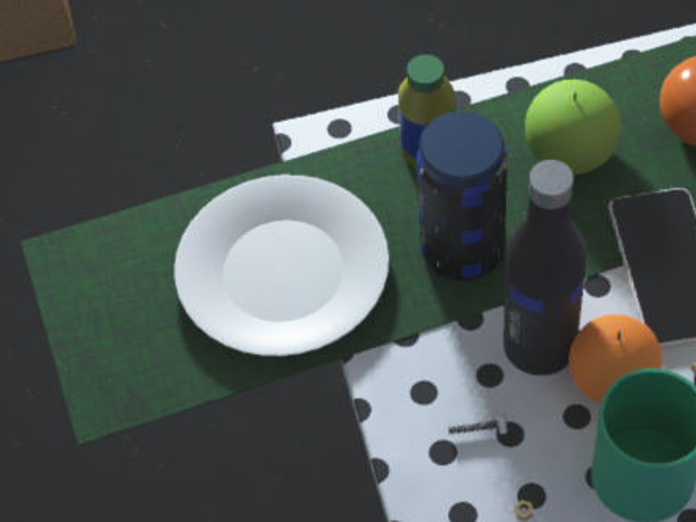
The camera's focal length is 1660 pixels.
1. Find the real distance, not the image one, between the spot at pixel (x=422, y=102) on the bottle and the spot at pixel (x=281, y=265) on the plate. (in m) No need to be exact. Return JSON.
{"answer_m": 0.2}
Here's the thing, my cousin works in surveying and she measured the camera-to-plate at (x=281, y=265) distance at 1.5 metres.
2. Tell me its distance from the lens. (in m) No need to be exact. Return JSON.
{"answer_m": 1.5}
